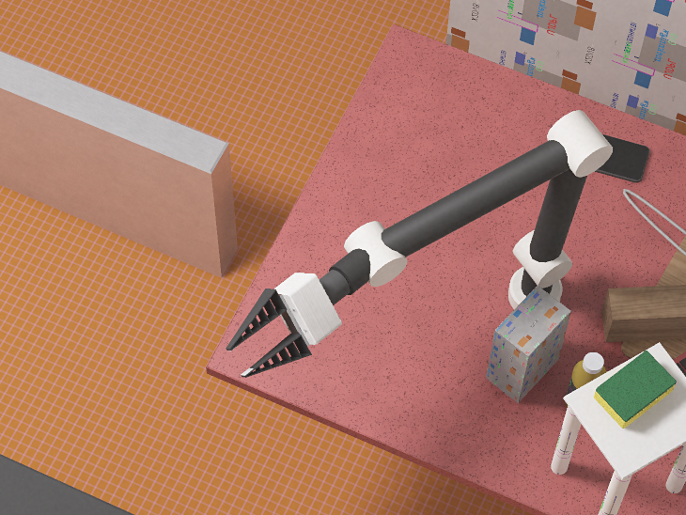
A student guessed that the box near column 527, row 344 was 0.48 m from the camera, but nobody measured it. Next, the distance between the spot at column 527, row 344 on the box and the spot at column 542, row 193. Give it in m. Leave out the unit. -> 0.4
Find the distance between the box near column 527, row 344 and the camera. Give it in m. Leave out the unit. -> 2.82
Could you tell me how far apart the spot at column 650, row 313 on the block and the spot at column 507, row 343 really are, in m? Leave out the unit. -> 0.26
